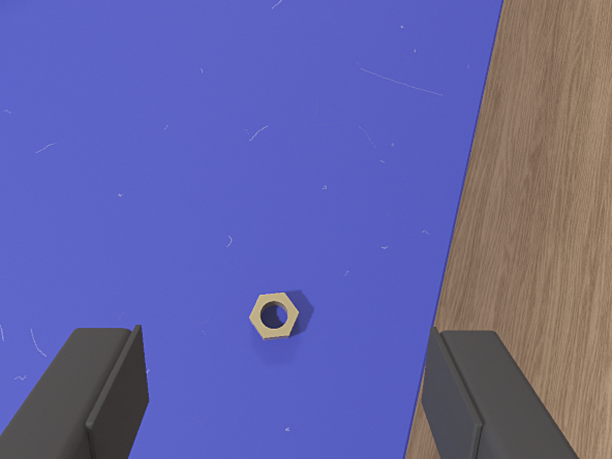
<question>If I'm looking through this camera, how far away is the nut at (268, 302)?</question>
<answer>I'd estimate 32.3 centimeters.</answer>
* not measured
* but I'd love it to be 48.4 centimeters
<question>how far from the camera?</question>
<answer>Close to 32.3 centimeters.</answer>
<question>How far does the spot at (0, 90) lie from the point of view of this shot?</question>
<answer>37.4 centimeters.</answer>
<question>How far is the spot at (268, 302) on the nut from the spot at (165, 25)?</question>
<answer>22.3 centimeters or so.</answer>
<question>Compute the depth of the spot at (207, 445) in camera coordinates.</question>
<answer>The depth is 30.8 centimeters.</answer>
